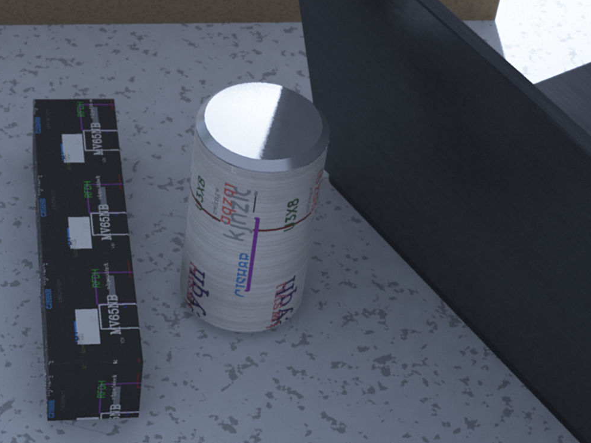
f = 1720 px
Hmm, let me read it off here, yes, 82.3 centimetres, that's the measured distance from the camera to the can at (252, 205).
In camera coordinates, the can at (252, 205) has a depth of 82.3 centimetres.
